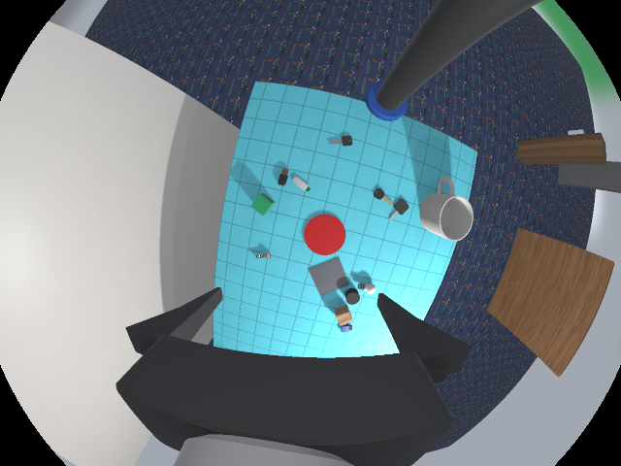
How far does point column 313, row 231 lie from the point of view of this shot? 0.426 meters
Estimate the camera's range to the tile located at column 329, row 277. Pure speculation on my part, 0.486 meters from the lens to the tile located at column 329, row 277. 0.448 meters
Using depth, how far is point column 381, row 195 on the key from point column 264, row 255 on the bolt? 0.274 meters
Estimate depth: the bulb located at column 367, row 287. 0.433 meters
